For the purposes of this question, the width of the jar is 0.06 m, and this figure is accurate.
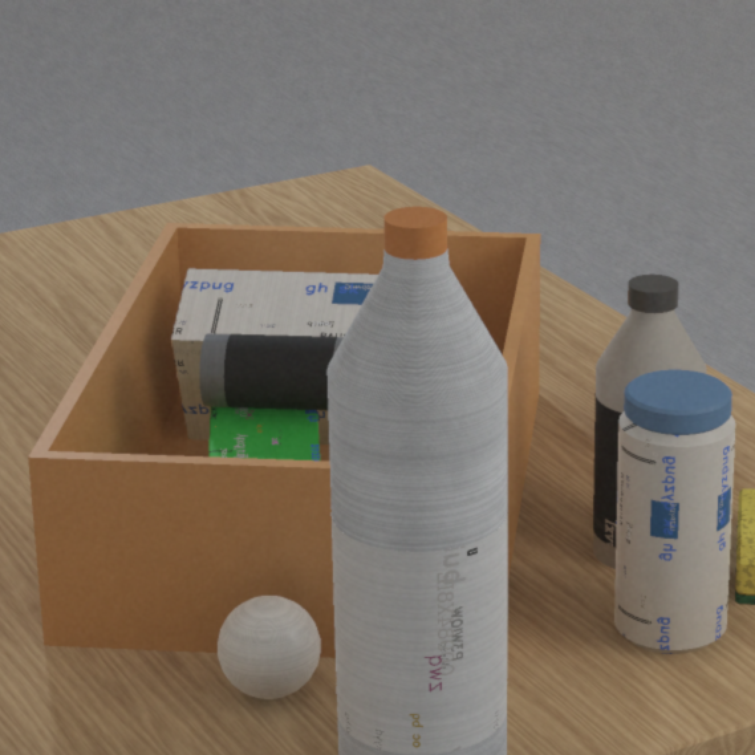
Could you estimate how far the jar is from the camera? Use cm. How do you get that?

True size: about 6.0 cm (given)
Endpoints: (618, 510), (730, 513)
Size in the image = sqrt((730 - 618)^2 + (513 - 510)^2) = 112 px
Focal length: about 2490 px
Distance from the camera = focal length * true size / size in the image = 2490 * 6.0 / 112 = 133.4 cm
